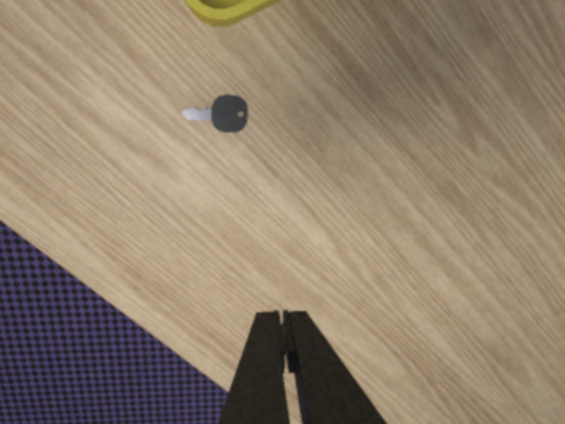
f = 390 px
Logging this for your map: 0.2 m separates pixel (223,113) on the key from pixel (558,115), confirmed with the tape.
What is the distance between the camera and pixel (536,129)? Roughly 0.253 m.
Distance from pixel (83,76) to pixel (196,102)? Roughly 0.062 m.
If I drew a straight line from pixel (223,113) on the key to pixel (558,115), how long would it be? 0.2 m.
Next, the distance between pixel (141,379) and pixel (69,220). Roughly 0.871 m.
